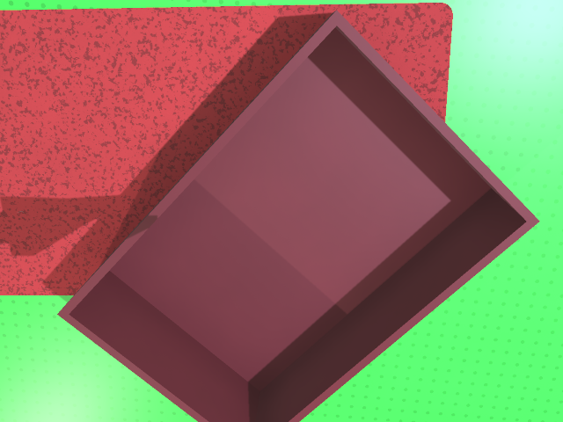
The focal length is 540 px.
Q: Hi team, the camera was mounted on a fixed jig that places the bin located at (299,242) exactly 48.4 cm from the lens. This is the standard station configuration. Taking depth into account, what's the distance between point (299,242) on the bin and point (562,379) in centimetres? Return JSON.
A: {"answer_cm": 29.3}
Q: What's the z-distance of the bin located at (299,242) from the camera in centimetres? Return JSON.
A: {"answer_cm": 48.4}
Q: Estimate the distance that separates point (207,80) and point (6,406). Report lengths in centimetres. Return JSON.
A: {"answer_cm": 39.9}
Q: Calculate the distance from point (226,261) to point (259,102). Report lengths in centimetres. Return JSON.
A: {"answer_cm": 18}
